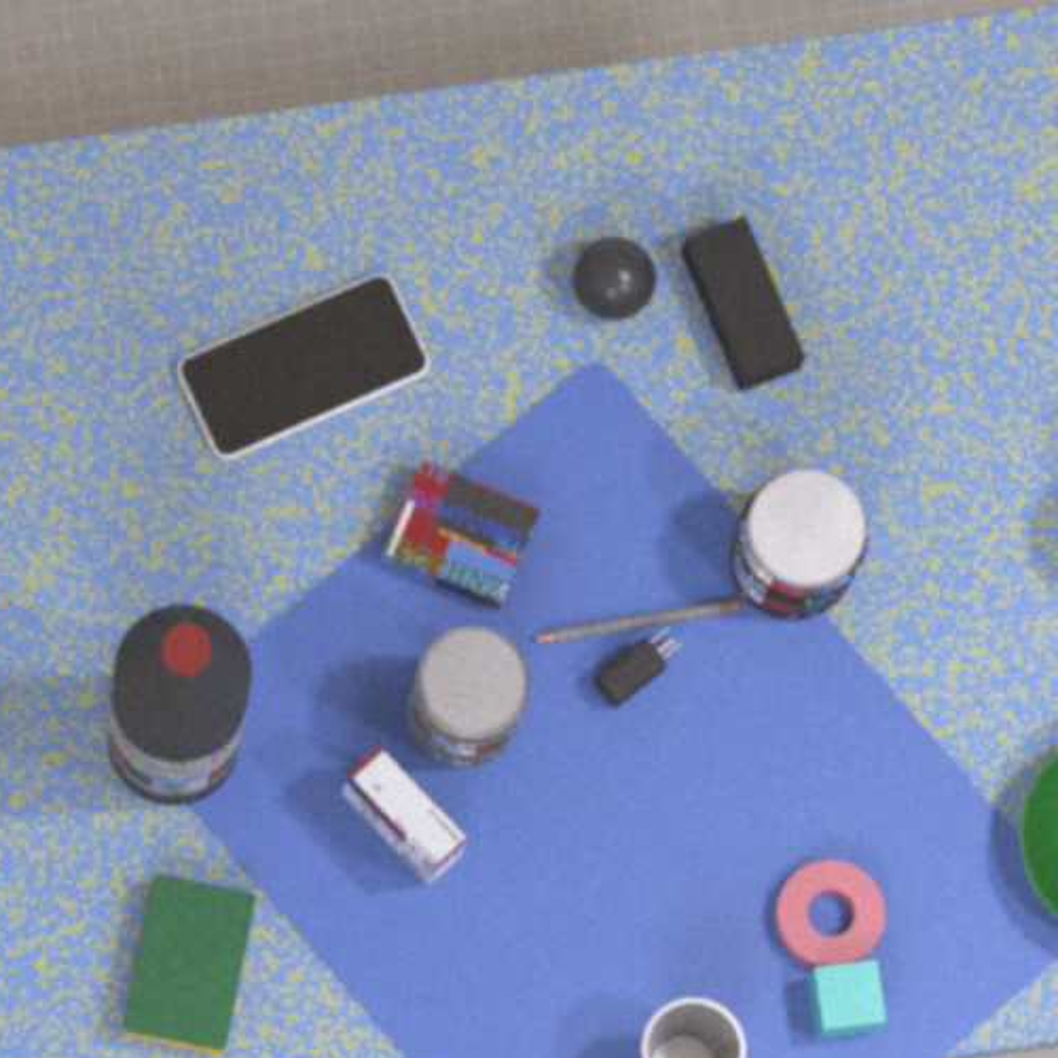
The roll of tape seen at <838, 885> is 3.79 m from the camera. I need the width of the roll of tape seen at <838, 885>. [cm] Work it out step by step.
Distance from the camera ~ 379.0 cm (as stated)
Edges: (775, 915), (883, 915)
Size in pixels = 883 - 775 = 108 px
Focal length ~ 7890 px
Real size = distance from the camera * size in pixels / focal length = 379.0 * 108 / 7890 = 5.2 cm
